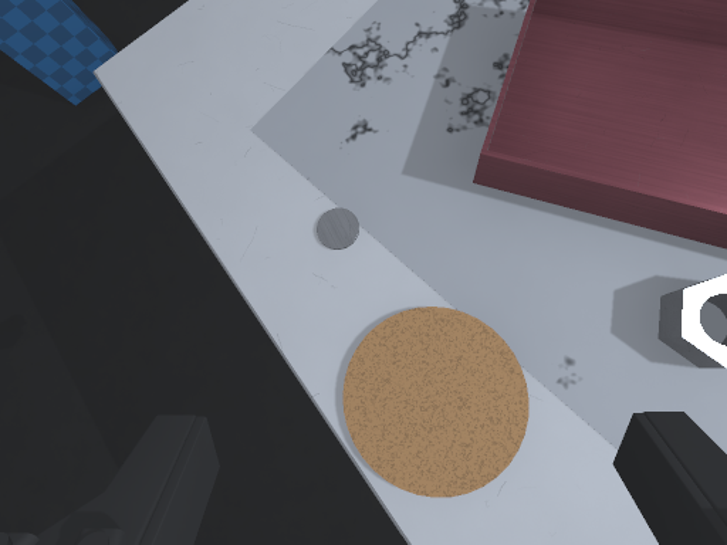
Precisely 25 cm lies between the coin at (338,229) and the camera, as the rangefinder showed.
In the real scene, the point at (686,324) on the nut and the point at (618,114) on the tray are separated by 12 cm, point to point.
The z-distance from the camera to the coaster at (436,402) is 22 cm.
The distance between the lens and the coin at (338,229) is 25 cm.
